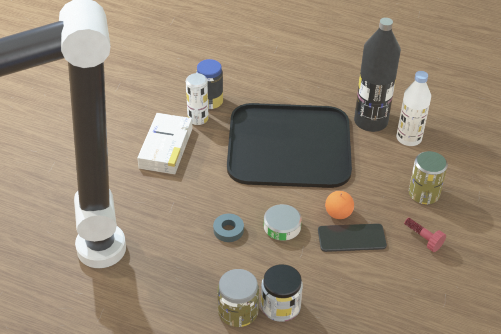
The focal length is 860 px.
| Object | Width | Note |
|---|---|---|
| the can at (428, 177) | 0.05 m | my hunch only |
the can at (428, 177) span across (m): 0.07
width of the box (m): 0.1
